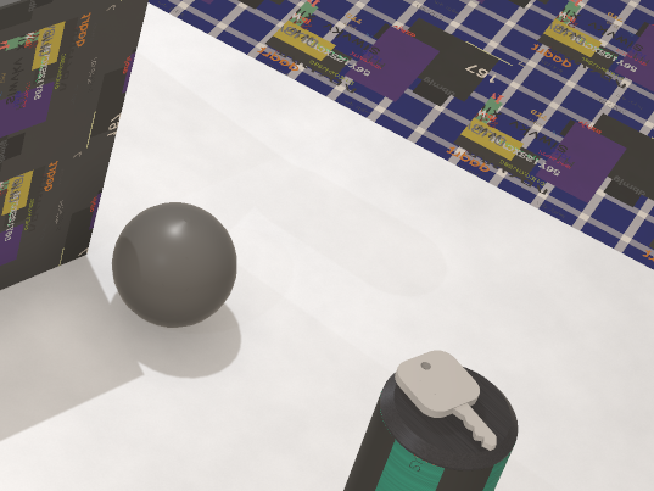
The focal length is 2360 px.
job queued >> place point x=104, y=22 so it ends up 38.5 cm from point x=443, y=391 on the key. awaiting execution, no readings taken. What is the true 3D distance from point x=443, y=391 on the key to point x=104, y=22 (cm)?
roughly 36.7 cm
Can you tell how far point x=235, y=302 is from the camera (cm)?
roughly 129.4 cm
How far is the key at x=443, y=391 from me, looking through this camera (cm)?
roughly 86.9 cm
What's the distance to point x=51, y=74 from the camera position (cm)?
roughly 115.9 cm
